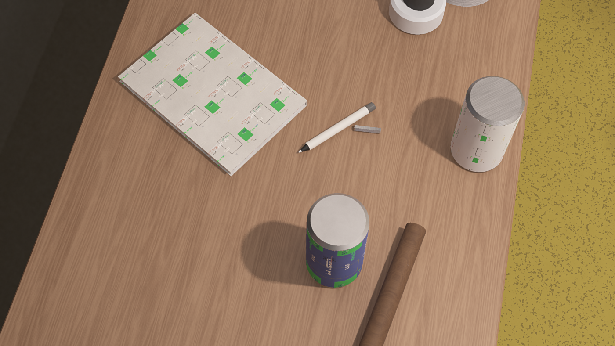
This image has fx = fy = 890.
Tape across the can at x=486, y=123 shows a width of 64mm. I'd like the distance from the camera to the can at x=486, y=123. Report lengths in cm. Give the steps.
True span = 6.4 cm (from the question)
Edge pixels: (460, 112), (512, 135)
Span in pixels = sqrt((512 - 460)^2 + (135 - 112)^2) = 57 px
Depth = focal length * true span / span in pixels = 890 * 6.4 / 57 = 99.9 cm
